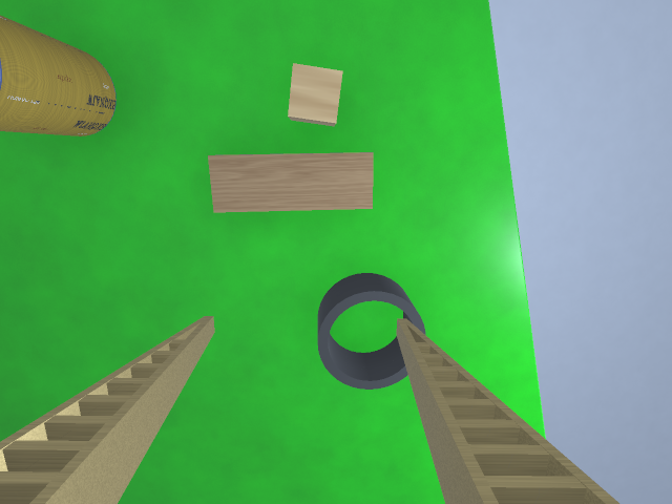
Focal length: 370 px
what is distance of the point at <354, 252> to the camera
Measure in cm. 35 cm
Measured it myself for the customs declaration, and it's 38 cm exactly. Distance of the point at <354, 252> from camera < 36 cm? No
